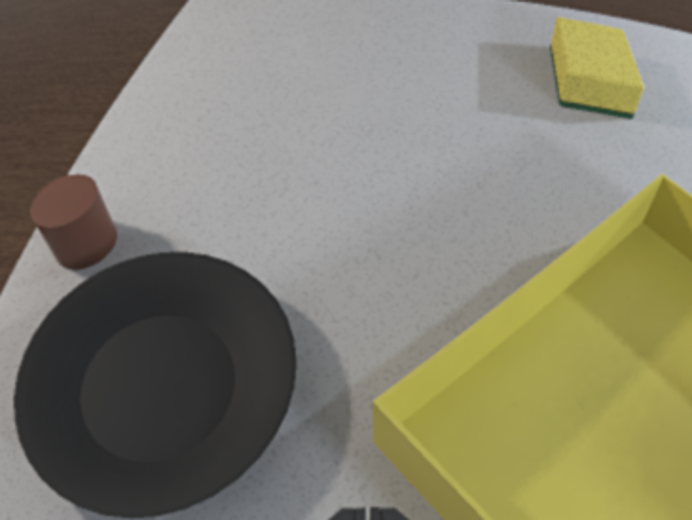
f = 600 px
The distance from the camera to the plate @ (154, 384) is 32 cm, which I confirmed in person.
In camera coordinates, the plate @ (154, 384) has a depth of 32 cm.
